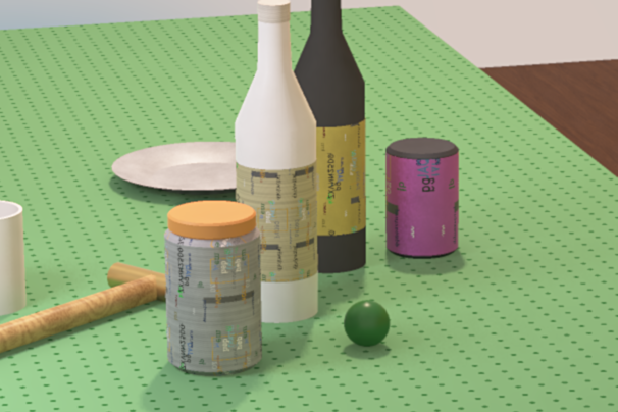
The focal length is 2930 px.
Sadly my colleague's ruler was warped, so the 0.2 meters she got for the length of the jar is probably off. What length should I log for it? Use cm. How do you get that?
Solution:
Distance ≈ 262.8 cm
Endpoints: (211, 201), (214, 375)
Size in pixels = √((214 - 211)² + (375 - 201)²) = 174 px
True size = distance · size in pixels / focal length = 262.8 · 174 / 2930 = 15.6 cm
